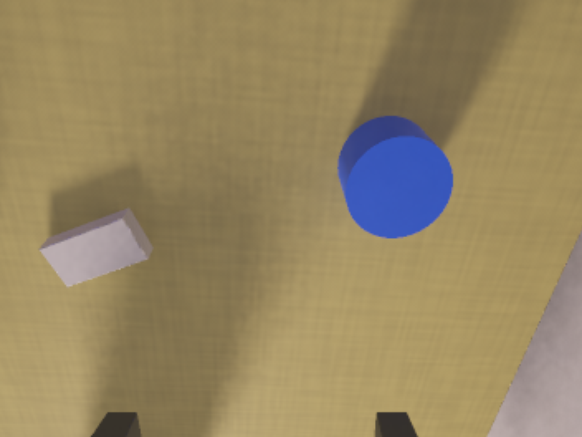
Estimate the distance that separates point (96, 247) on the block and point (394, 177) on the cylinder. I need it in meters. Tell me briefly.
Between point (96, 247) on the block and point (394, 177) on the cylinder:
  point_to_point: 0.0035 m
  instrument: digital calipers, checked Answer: Roughly 0.134 m. The 0.0035 m figure must have the wrong number or unit.
